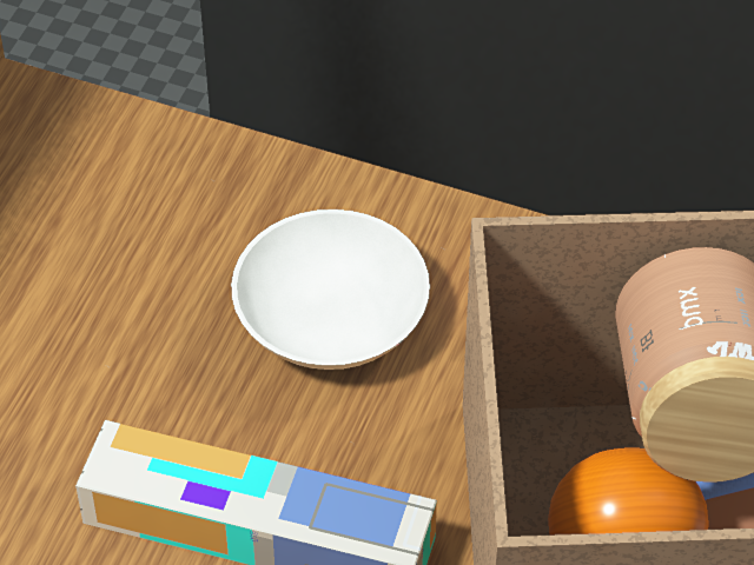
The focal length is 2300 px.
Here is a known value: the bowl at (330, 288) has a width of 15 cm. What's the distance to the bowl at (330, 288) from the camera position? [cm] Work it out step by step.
Physical size ≈ 15.0 cm (as stated)
Edge pixels: (232, 289), (428, 289)
Size in pixels = 428 - 232 = 196 px
Depth = focal length · physical size / size in pixels = 2300 · 15.0 / 196 = 176.0 cm
